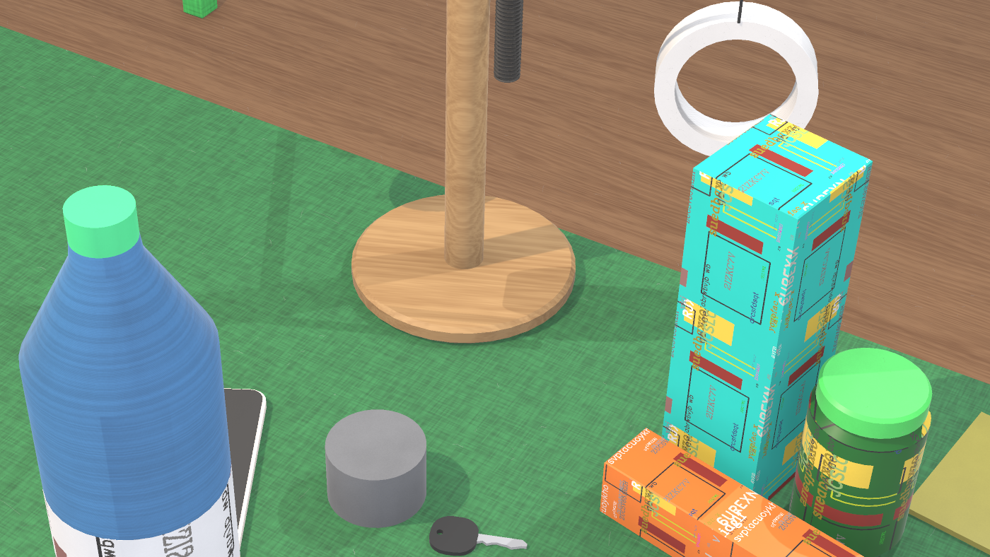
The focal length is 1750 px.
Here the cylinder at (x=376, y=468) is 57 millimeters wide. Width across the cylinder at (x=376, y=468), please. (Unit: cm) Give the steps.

Physical size = 5.7 cm (as stated)
No estimate is needed, so the answer is 5.7 cm.
